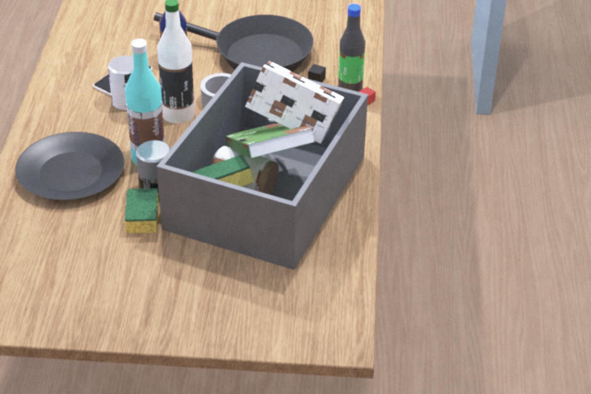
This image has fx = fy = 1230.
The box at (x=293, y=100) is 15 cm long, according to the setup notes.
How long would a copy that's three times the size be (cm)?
45
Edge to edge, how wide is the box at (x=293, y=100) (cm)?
9
